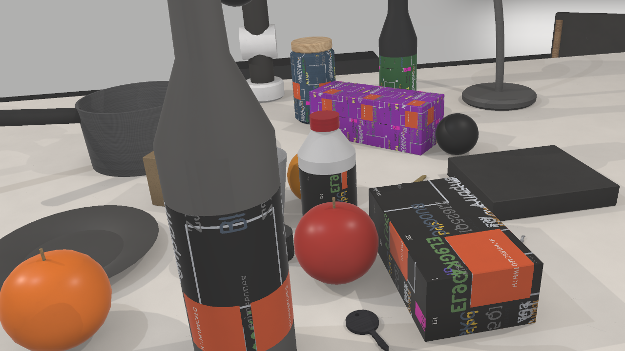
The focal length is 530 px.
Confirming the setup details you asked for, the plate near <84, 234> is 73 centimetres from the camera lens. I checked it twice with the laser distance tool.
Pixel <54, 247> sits 70.3 centimetres from the camera.
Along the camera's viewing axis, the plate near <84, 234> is 73 centimetres out.
